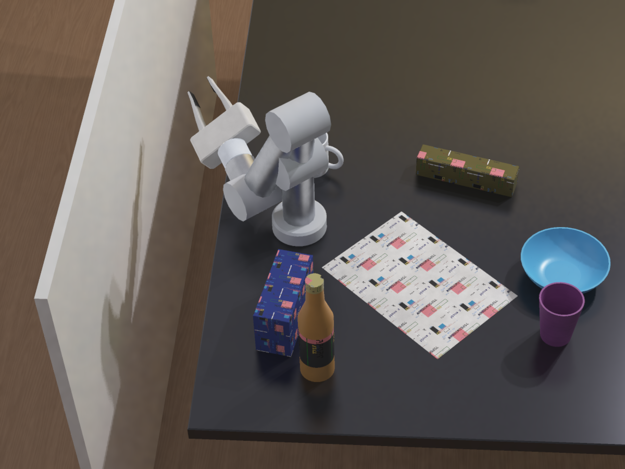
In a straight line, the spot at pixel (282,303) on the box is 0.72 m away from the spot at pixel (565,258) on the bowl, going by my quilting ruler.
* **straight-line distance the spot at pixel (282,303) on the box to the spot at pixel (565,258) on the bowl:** 0.72 m
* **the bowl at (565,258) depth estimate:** 3.17 m
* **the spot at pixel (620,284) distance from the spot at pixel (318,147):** 0.78 m
